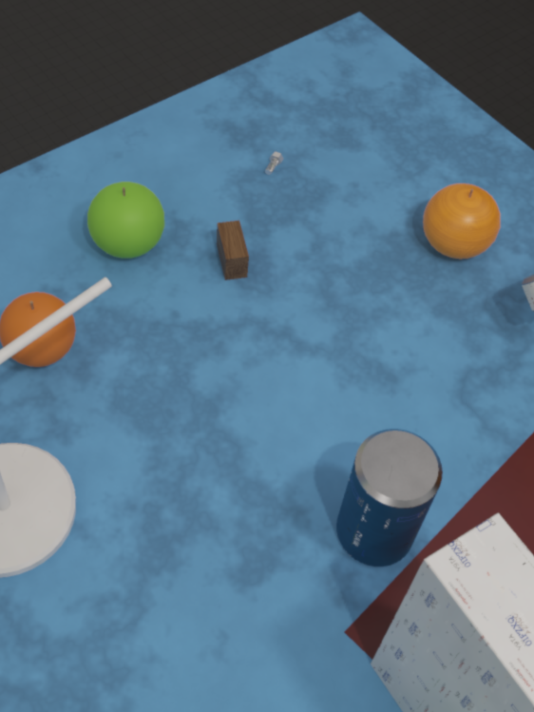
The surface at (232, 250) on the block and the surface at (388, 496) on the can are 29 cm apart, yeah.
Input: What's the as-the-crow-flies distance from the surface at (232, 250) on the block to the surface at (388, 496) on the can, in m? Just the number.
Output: 0.29
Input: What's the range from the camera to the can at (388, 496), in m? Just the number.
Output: 0.609
